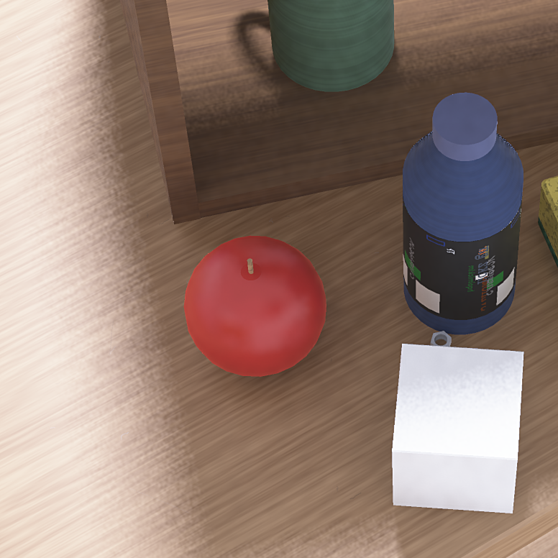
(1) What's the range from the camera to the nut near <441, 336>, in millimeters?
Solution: Close to 1095 mm.
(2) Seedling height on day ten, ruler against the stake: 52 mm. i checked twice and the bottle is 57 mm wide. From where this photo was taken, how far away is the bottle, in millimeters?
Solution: The depth is 1004 mm.
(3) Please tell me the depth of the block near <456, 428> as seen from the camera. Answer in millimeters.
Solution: 1000 mm.
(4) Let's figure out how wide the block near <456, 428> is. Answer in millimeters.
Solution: 58 mm
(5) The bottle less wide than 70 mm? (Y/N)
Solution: Y
